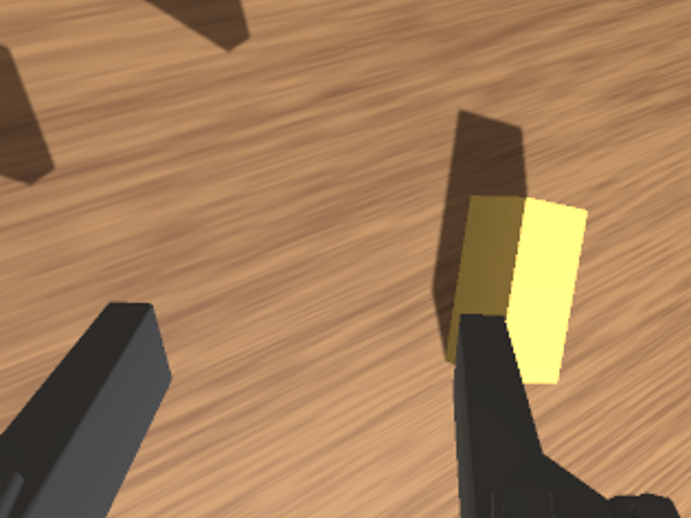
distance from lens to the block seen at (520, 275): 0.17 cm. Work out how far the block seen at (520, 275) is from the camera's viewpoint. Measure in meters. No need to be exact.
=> I think there's been a mix-up: it looks like 0.17 meters, not 0.17 cm.
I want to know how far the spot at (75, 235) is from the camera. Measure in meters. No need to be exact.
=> 0.15 meters
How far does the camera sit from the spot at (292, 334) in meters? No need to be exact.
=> 0.17 meters
